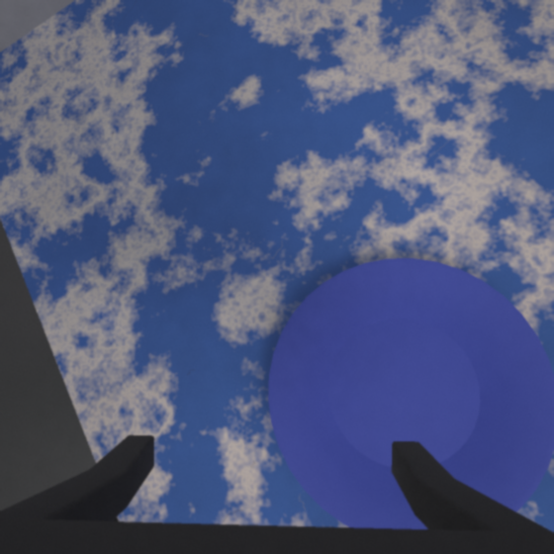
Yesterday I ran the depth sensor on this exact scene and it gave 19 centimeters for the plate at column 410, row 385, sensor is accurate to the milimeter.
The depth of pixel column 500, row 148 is 21 centimeters.
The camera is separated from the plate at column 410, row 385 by 19 centimeters.
